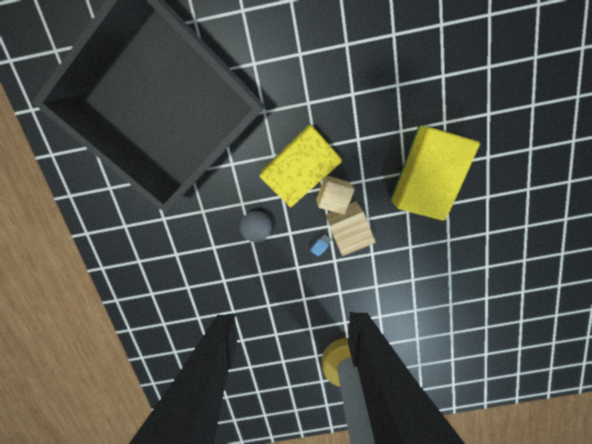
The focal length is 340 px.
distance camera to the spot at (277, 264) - 511 millimetres
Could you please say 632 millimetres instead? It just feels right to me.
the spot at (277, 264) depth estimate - 511 millimetres
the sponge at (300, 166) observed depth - 422 millimetres
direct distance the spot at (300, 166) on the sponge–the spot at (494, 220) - 299 millimetres
